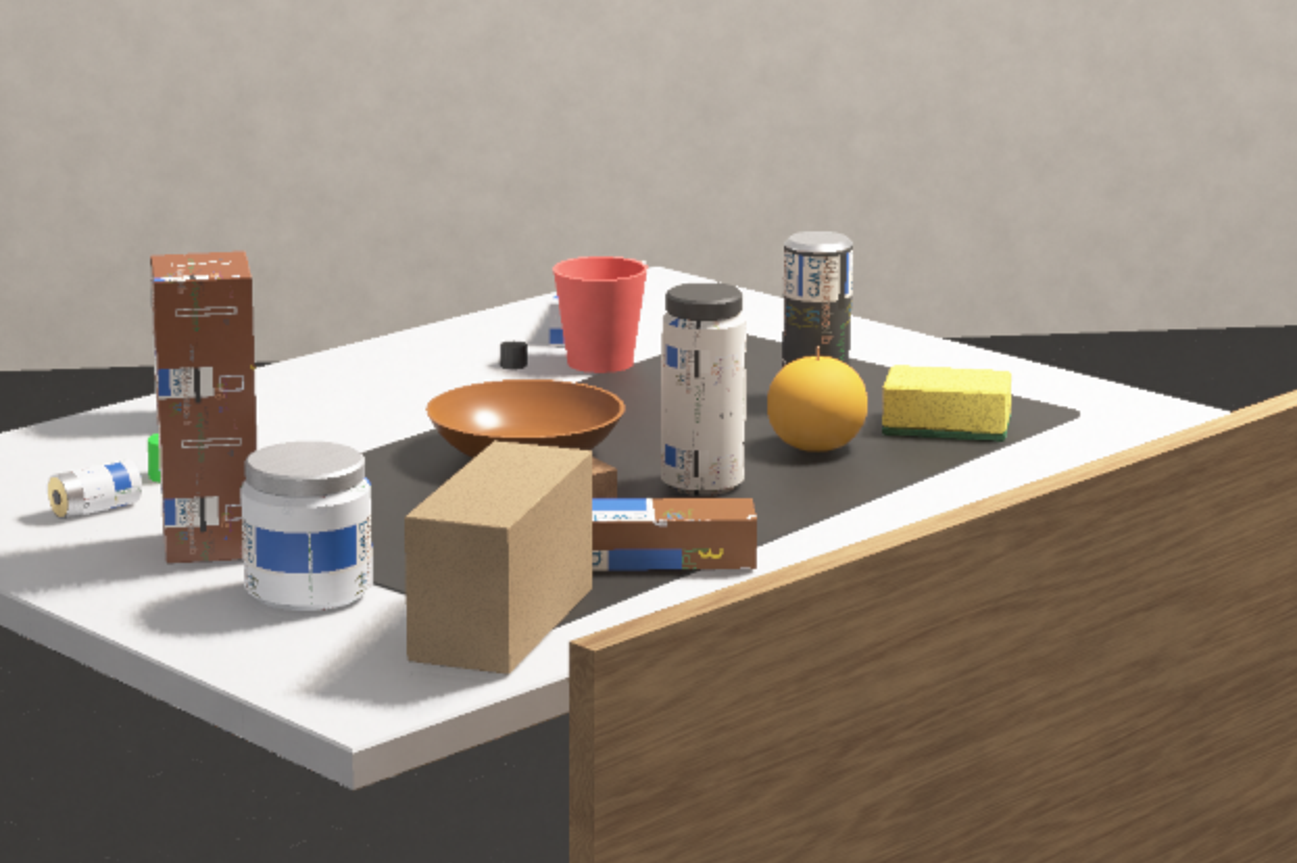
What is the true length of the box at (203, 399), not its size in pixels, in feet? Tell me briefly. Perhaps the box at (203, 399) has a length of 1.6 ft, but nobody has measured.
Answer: The longest visible dimension of the box at (203, 399) is 0.7 ft.
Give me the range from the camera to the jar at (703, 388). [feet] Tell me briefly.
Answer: In camera coordinates, the jar at (703, 388) has a depth of 7.6 ft.
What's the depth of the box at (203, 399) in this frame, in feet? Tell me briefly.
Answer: In camera coordinates, the box at (203, 399) has a depth of 7.2 ft.
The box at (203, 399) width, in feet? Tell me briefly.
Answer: The true width of the box at (203, 399) is 0.2 ft.
